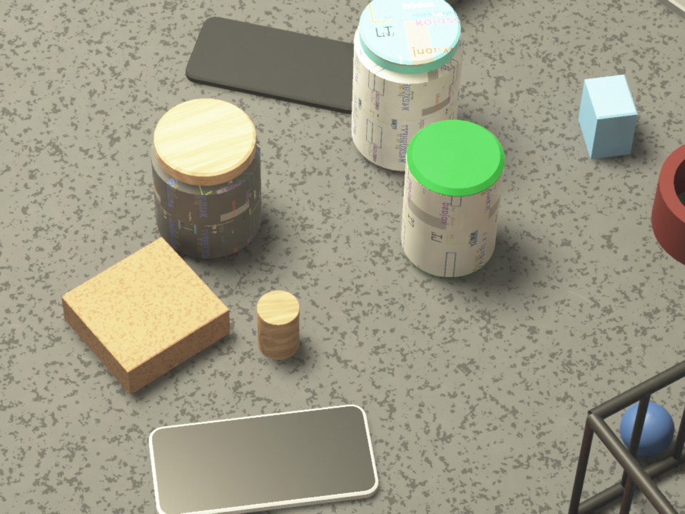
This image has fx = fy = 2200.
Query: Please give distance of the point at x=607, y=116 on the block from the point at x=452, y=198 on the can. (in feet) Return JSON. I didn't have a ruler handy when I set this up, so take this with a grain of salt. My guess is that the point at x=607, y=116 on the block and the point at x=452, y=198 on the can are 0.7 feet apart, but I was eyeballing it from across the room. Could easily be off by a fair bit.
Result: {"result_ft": 0.6}
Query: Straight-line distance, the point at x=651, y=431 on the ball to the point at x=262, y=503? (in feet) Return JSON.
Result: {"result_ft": 0.9}
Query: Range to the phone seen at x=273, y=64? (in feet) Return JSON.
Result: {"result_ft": 6}
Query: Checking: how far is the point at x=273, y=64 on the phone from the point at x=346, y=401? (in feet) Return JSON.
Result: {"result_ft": 1.1}
